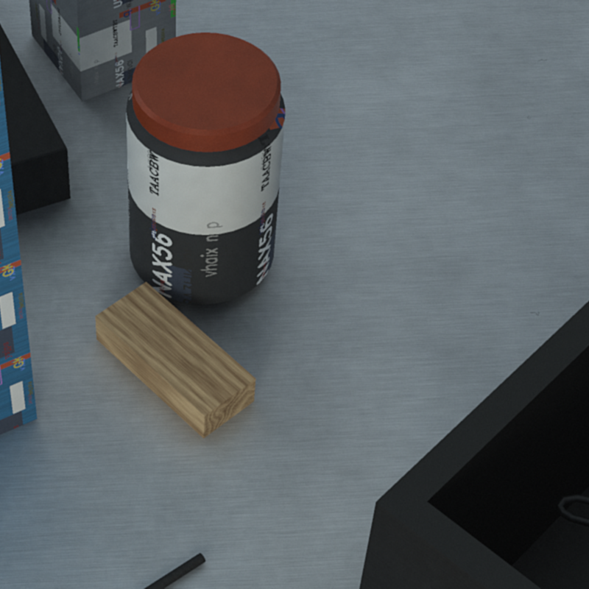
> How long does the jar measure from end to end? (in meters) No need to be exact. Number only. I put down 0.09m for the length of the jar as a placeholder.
0.14
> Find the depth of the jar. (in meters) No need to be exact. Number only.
0.78
